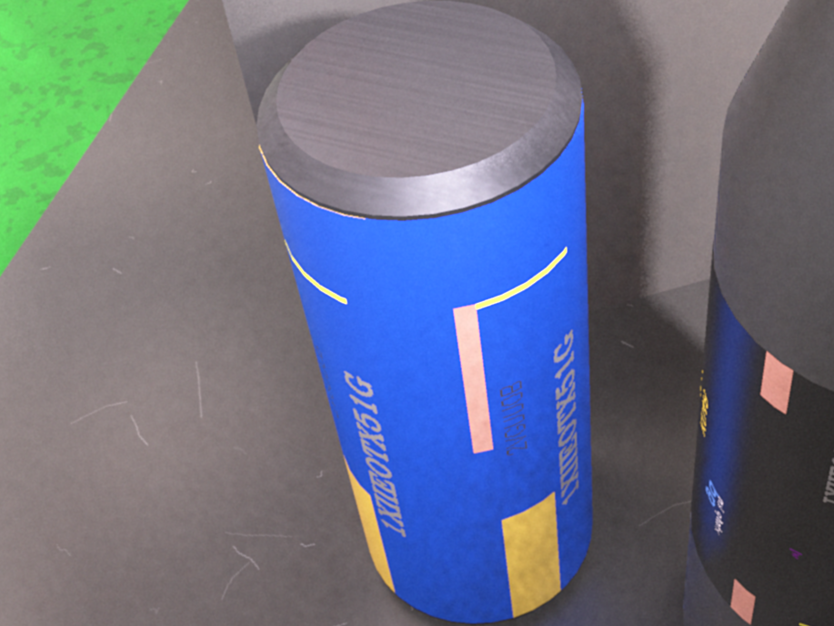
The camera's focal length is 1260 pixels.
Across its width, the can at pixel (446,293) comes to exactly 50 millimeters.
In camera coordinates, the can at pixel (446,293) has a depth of 197 millimeters.
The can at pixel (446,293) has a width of 50 millimeters.
